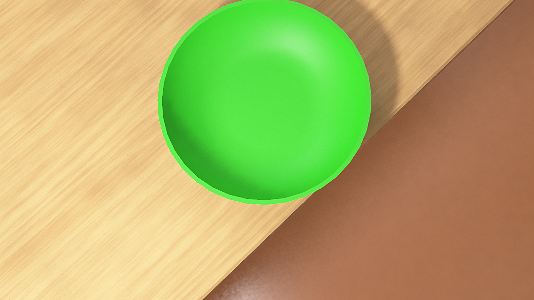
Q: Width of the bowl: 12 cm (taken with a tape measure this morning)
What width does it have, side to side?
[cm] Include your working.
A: Physical size ~ 12.0 cm (from the question)
Answer: 12.0 cm
